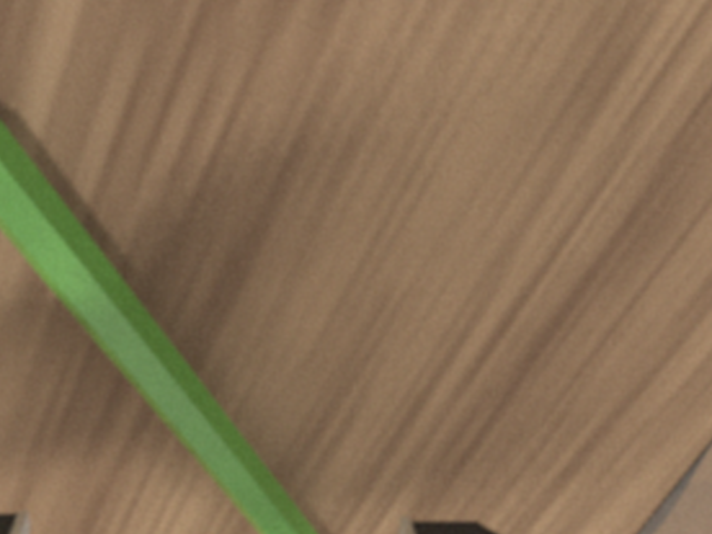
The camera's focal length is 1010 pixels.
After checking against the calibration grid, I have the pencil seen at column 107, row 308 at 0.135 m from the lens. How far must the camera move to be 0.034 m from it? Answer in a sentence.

It works out to 0.101 m.

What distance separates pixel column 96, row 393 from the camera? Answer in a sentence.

The camera sees pixel column 96, row 393 at a depth of 0.156 m.

